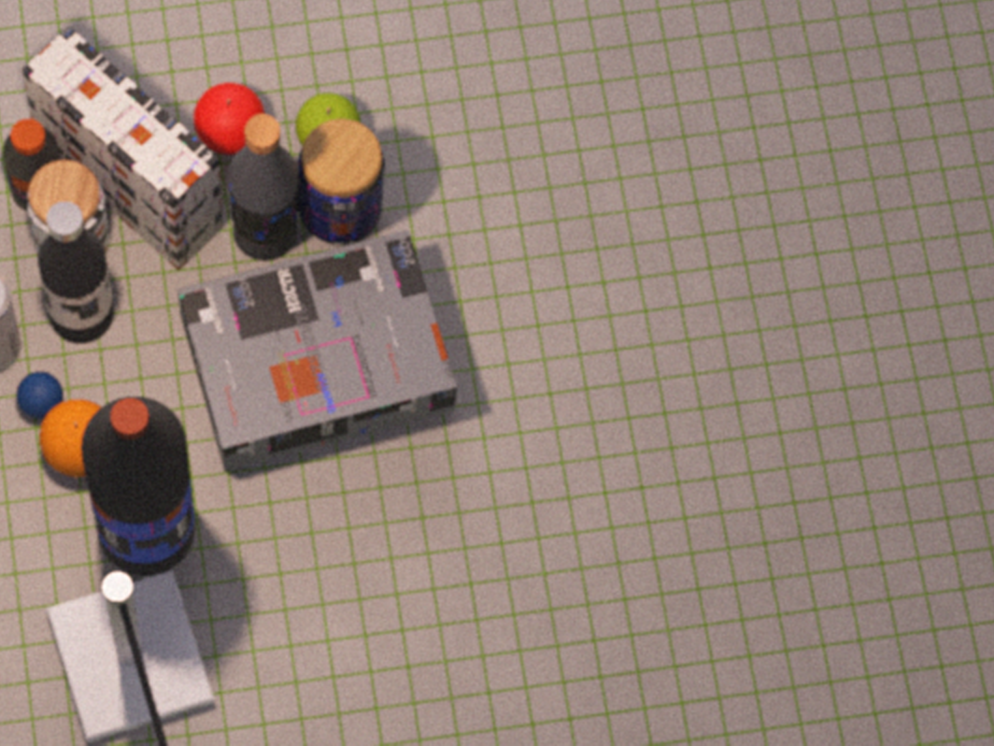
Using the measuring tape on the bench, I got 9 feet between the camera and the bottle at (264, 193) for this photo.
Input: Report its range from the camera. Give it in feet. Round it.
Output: 9 feet
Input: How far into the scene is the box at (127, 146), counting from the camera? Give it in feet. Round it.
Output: ~9 feet
